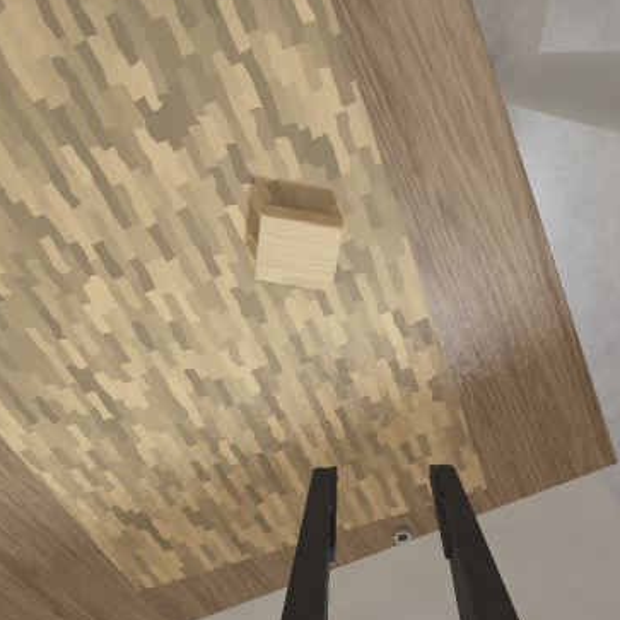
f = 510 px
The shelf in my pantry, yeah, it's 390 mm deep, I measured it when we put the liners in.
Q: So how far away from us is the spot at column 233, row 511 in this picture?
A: Approximately 479 mm.
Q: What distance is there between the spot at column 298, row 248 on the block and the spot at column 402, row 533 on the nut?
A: Somewhere around 305 mm.
